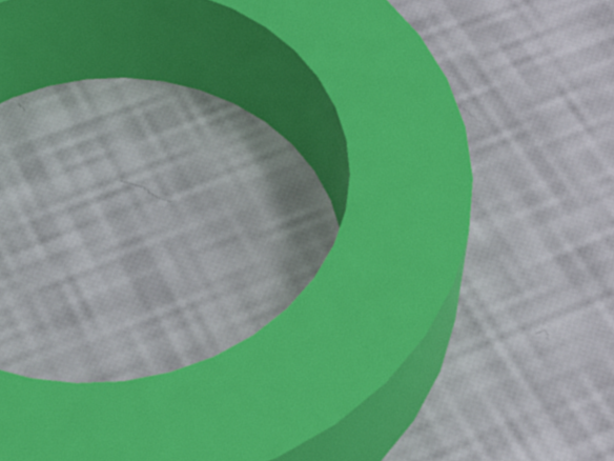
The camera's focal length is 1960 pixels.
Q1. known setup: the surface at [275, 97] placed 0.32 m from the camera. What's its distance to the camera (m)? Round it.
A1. The camera is 0.32 m from the surface at [275, 97].

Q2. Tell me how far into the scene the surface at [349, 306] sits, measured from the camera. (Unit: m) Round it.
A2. The camera is 0.28 m from the surface at [349, 306].

